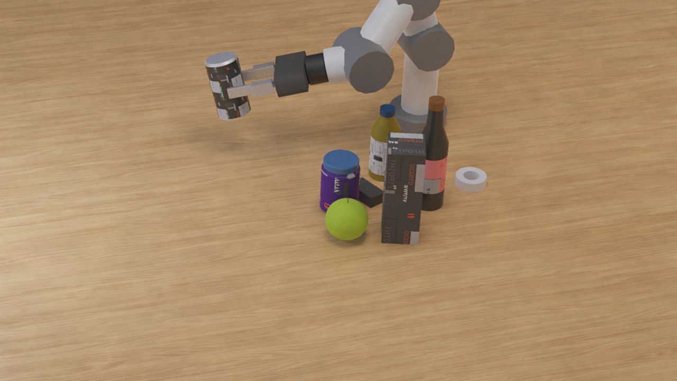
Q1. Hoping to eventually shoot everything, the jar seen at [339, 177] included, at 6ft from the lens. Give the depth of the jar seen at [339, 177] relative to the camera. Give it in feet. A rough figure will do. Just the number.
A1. 10

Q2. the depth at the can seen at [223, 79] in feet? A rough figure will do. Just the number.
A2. 10

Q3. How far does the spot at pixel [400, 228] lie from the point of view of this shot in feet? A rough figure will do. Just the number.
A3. 10

